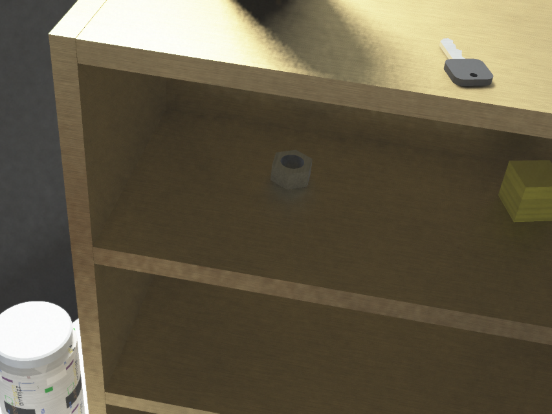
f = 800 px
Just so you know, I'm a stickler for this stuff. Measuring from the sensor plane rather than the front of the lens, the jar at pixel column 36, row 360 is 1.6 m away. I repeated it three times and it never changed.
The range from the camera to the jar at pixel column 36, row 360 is 1.6 m.
